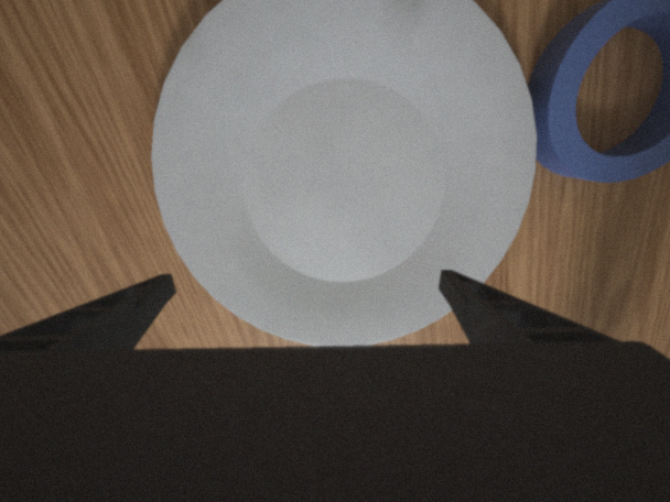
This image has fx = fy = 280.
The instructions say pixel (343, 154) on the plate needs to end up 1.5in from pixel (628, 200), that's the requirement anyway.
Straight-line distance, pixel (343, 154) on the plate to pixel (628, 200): 8.8in.
